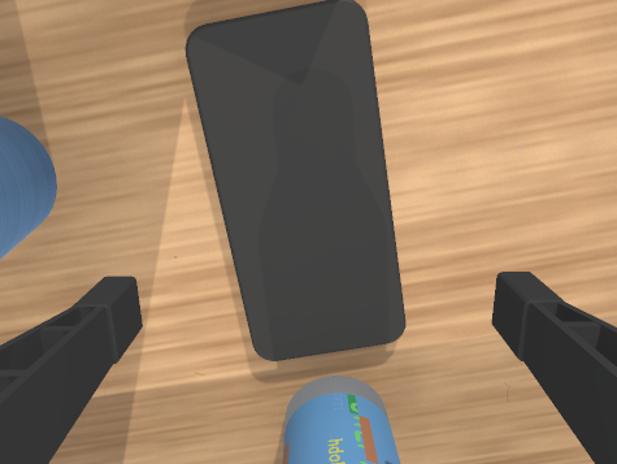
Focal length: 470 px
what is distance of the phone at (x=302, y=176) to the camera 20.7 cm.
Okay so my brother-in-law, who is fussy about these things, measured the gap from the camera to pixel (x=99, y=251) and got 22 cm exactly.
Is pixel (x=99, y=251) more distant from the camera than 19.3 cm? Yes.
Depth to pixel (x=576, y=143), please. 20.9 cm.
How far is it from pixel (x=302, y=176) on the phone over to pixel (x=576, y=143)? 12.1 cm.
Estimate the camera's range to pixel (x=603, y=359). 8.4 cm.
